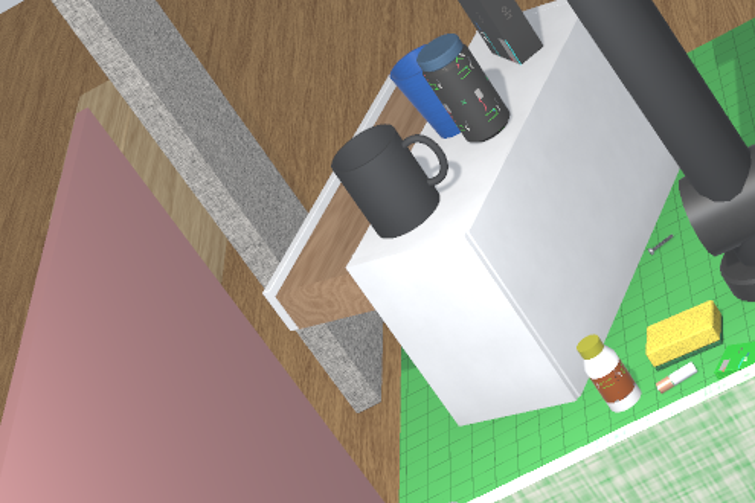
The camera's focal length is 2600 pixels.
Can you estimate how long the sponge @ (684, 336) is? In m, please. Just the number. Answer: 0.1
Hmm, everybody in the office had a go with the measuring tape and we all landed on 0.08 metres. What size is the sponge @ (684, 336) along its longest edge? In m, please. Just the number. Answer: 0.08
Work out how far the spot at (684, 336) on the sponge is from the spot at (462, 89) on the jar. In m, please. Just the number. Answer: 0.34
